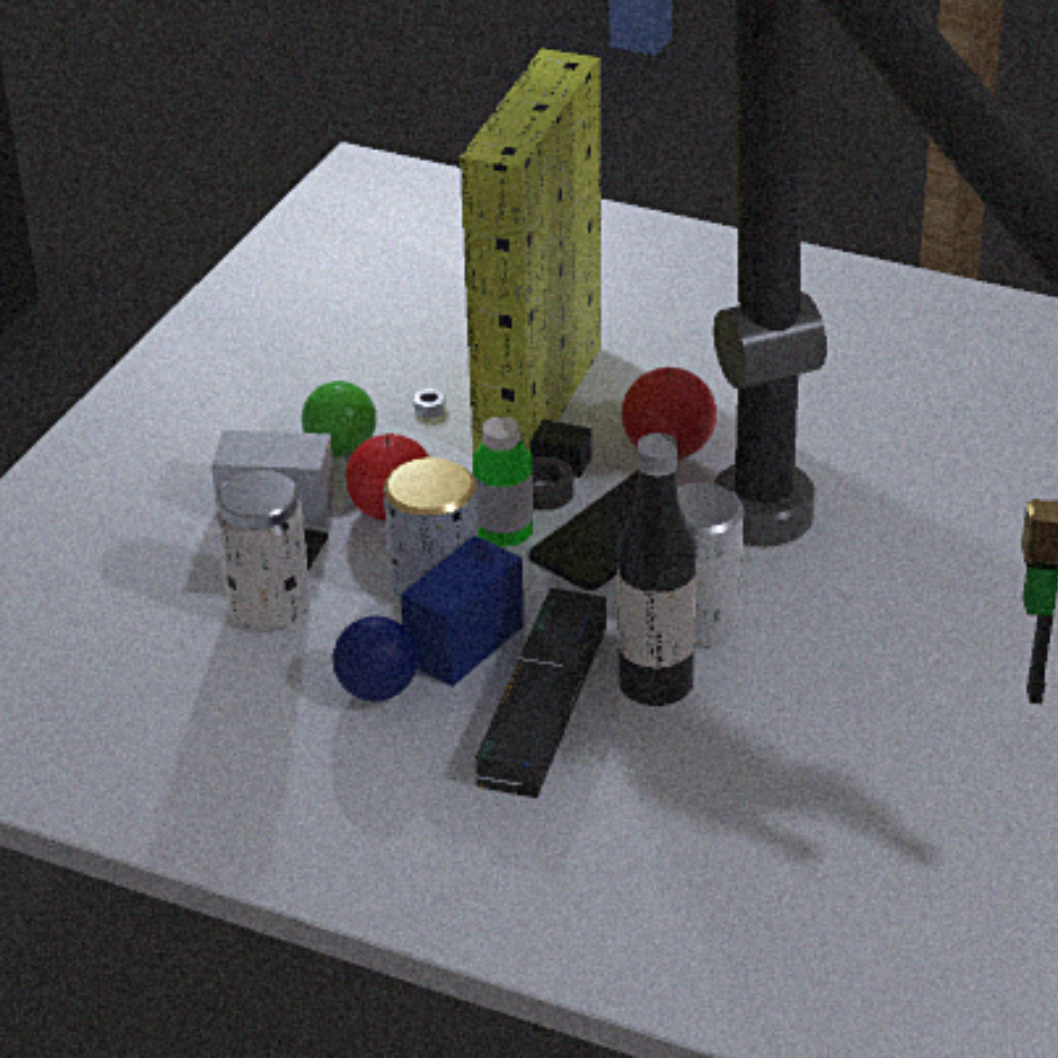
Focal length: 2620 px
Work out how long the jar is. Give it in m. 0.13 m.
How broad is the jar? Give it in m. 0.07 m.
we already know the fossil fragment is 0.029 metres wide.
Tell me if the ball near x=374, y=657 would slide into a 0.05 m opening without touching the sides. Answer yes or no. No.
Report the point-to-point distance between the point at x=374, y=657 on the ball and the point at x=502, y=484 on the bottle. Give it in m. 0.22 m.
